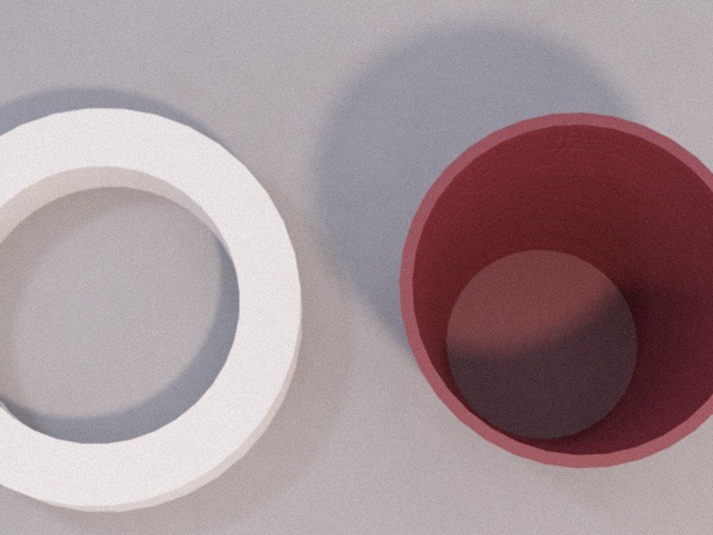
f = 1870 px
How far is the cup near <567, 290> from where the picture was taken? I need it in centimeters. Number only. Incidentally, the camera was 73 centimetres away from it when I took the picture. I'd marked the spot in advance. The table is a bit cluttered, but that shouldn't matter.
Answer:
73
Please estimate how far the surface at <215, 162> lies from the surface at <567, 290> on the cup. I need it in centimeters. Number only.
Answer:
14.6
